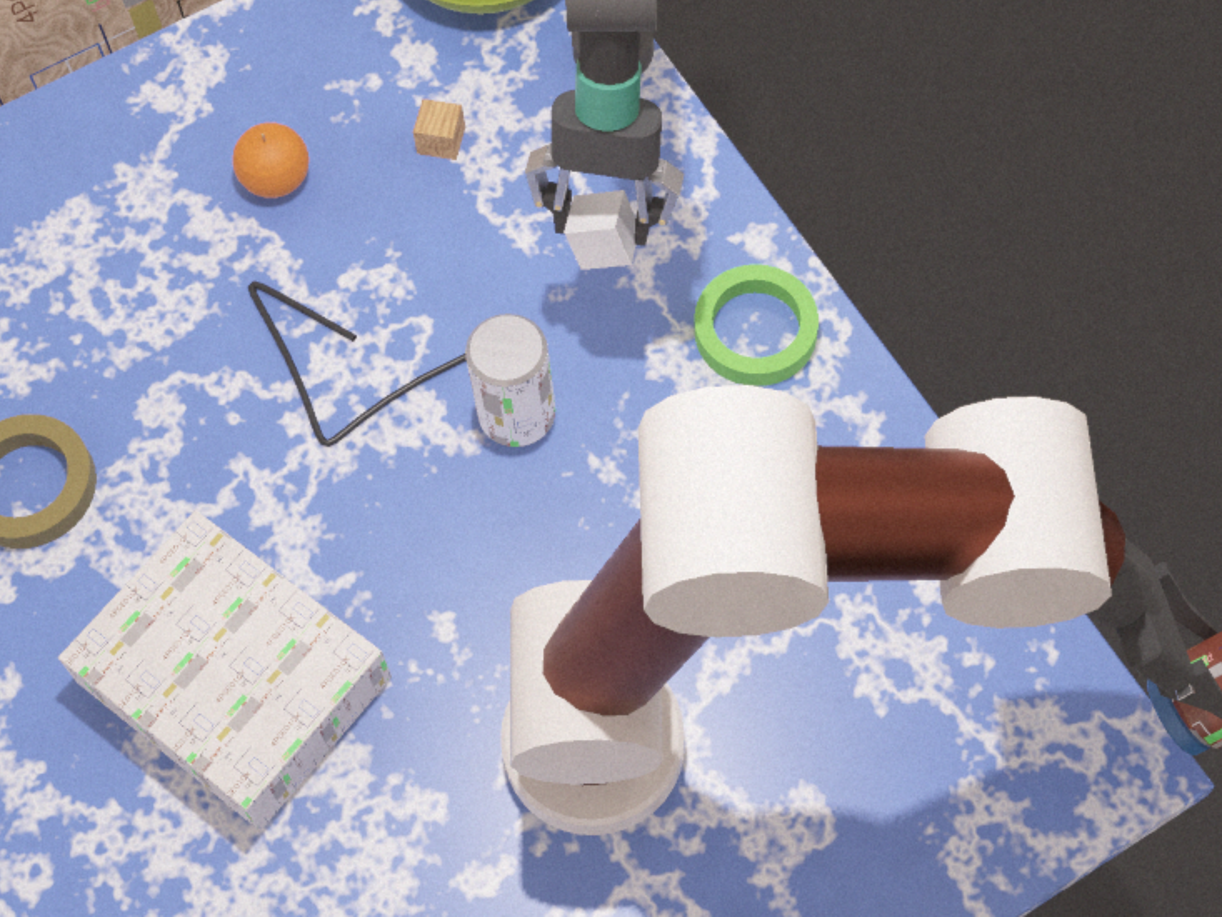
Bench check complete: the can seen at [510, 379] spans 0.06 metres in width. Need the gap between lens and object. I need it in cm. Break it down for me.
True size = 6.0 cm (from the question)
Edge pixels: (472, 388), (550, 372)
Size in the image = sqrt((550 - 472)^2 + (388 - 372)^2) = 80 px
Focal length ≈ 2140 px
Depth = focal length * true size / size in the image = 2140 * 6.0 / 80 = 160.5 cm
